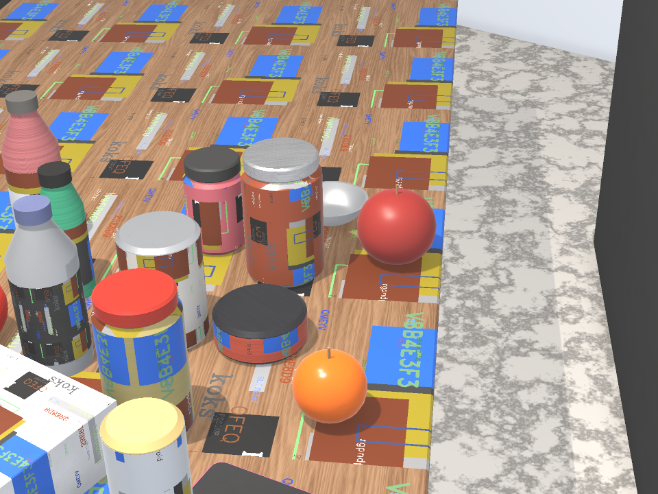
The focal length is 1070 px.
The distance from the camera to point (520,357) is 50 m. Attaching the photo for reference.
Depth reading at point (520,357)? I think there's been a mix-up: it looks like 1.945 m, not 50 m.
